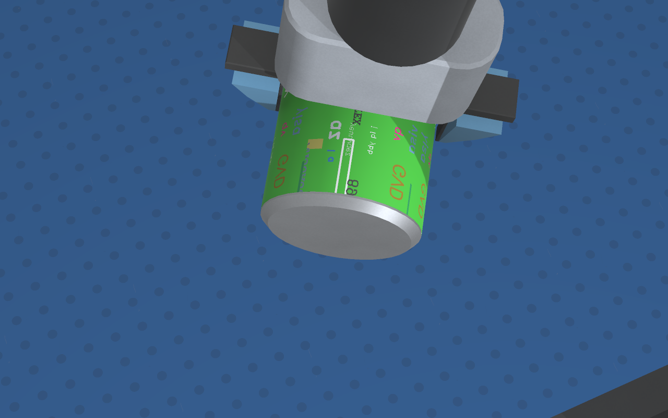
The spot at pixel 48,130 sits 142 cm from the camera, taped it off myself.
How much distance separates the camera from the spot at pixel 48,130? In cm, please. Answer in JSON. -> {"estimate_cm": 142}
